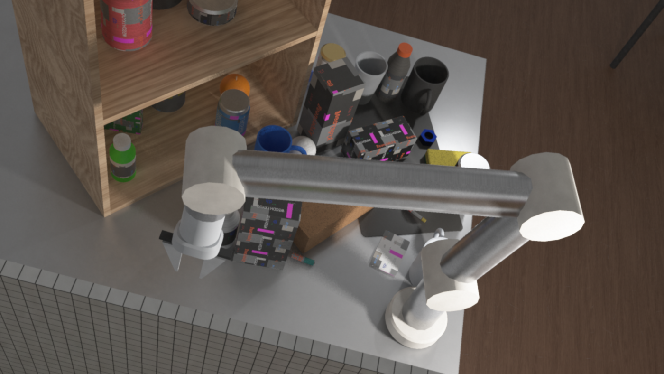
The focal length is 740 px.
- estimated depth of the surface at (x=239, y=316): 51.5 inches
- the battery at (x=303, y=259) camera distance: 54.5 inches
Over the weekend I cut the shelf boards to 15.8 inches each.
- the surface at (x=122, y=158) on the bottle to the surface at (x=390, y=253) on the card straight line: 20.8 inches
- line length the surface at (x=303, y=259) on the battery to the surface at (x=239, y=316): 6.4 inches
